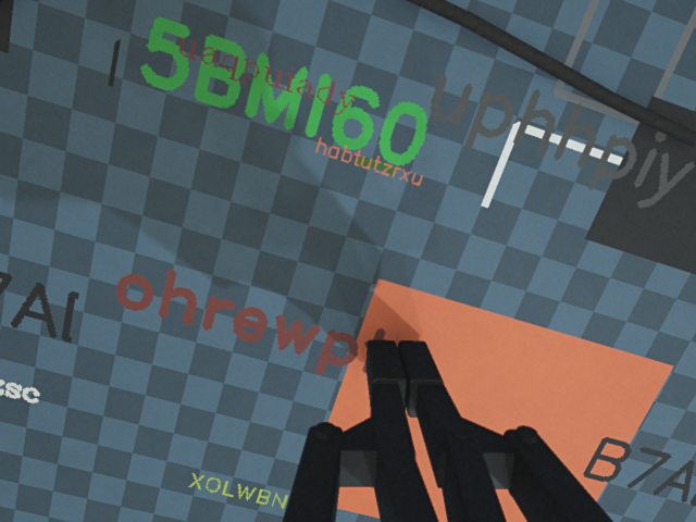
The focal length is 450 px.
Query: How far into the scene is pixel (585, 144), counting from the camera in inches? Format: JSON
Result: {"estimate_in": 5.5}
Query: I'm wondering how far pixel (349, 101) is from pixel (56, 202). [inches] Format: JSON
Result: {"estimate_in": 3.8}
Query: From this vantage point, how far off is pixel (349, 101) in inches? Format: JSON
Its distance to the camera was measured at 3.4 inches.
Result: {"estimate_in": 3.4}
